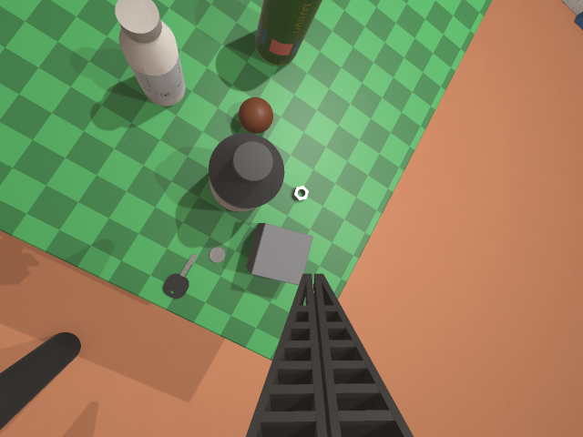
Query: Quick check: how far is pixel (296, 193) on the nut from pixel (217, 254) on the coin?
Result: Looks like 0.119 meters.
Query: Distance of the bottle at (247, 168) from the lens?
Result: About 0.234 meters from the camera.
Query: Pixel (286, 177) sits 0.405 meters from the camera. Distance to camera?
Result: 0.405 meters.
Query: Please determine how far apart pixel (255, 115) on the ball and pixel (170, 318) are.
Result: 0.9 meters
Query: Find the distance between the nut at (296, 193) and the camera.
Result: 0.399 meters.
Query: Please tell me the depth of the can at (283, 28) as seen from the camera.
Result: The depth is 0.326 meters.
